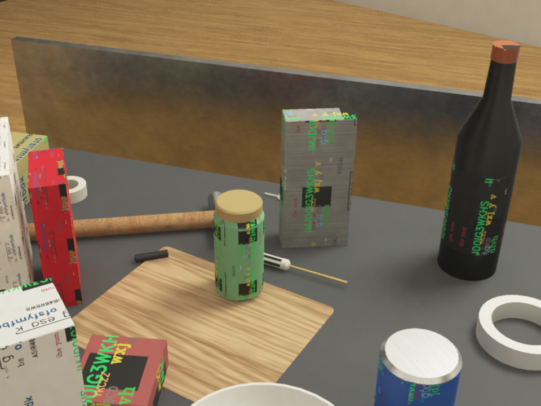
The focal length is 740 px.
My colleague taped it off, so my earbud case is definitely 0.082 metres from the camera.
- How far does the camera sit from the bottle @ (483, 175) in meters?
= 0.887
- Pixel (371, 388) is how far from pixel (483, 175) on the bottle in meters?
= 0.286
